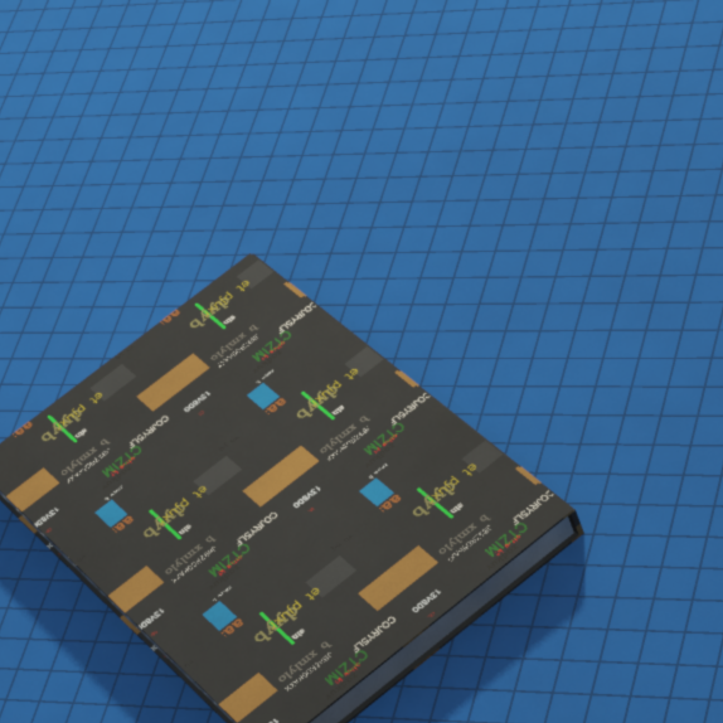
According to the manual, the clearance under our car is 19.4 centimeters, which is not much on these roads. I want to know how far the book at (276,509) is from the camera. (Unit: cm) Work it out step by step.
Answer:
Actual span ≈ 13.0 cm
Opposite edges: (141, 637), (402, 372)
Span in pixels = √((402 − 141)² + (637 − 372)²) = 372 px
Focal length ≈ 3210 px
Depth = focal length × actual span / span in pixels = 3210 × 13.0 / 372 = 112.2 cm
